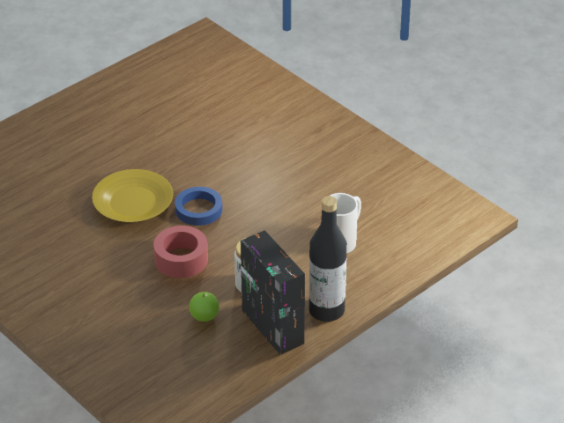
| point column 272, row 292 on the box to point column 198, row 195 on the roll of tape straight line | 0.52 m. |
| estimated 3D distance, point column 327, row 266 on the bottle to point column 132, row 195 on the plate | 0.61 m. |
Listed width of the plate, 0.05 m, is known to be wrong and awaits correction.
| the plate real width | 0.18 m. |
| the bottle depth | 3.31 m. |
